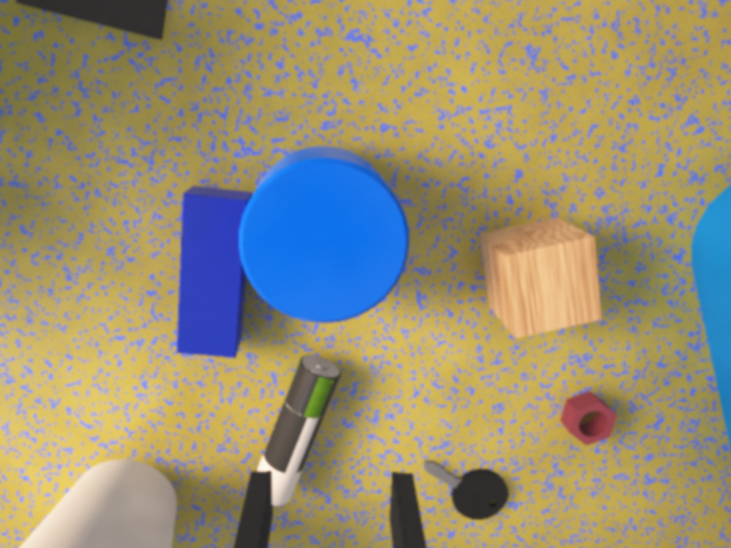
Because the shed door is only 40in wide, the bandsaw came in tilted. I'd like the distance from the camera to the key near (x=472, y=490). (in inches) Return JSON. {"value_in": 10.7}
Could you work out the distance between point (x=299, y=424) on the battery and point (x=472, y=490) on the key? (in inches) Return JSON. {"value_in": 3.7}
